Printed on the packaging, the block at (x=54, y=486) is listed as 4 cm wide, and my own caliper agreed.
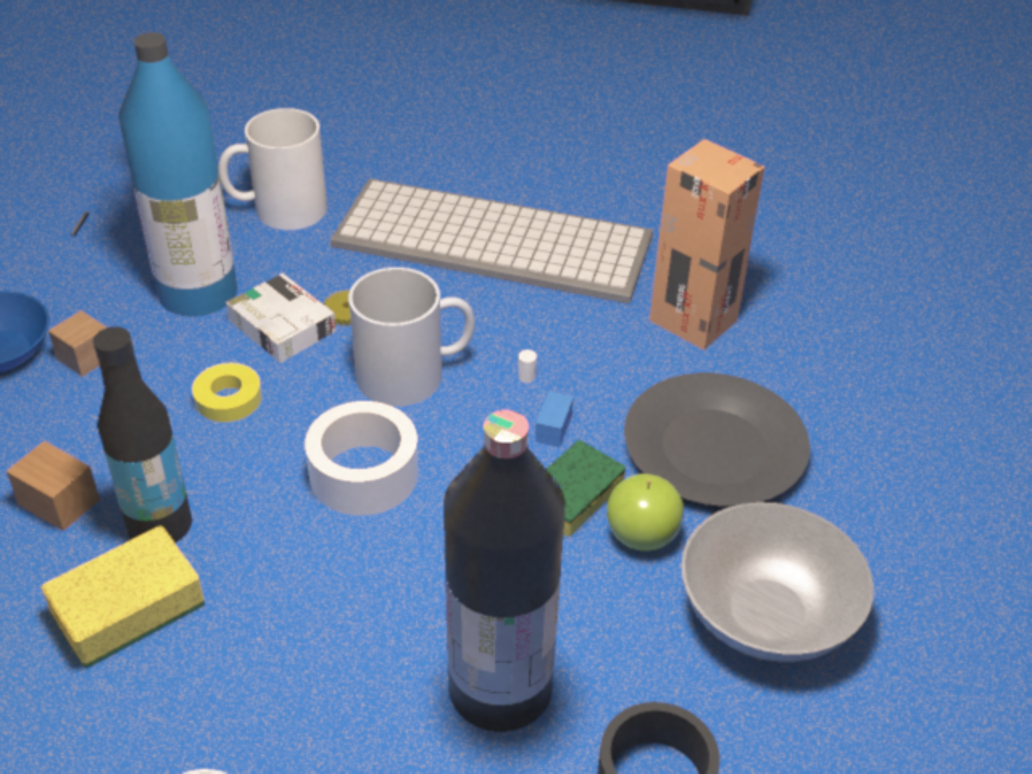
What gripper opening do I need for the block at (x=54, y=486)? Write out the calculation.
Actual size = 4.0 cm (given)
So the width is 4.0 cm.
